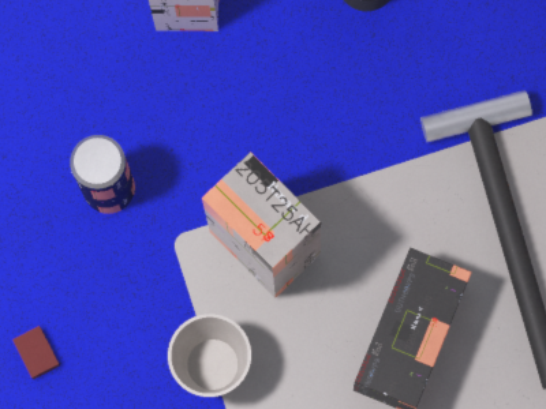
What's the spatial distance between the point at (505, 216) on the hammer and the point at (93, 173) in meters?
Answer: About 0.42 m, straight-line.
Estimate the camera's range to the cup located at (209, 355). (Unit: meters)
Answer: Maybe 2.3 m.
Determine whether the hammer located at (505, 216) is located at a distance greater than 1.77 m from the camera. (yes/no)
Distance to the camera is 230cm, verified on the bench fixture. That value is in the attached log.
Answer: Yes.
